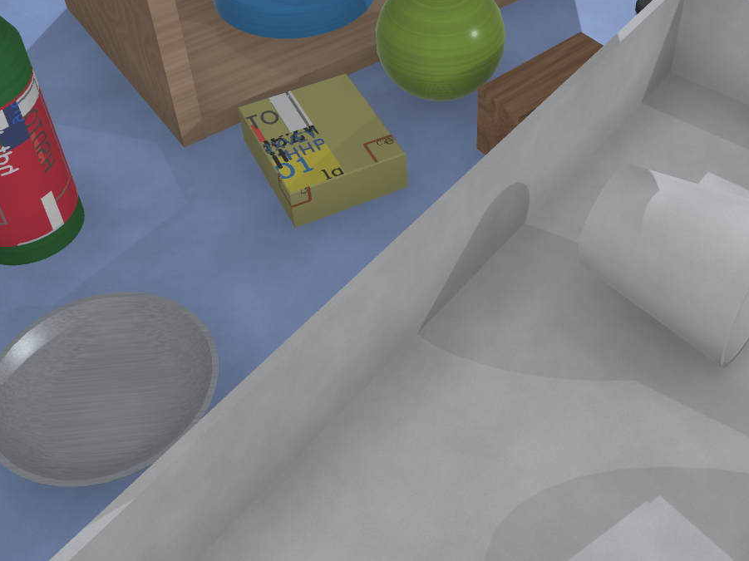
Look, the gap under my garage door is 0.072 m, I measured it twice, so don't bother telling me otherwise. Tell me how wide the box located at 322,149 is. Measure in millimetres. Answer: 75 millimeters
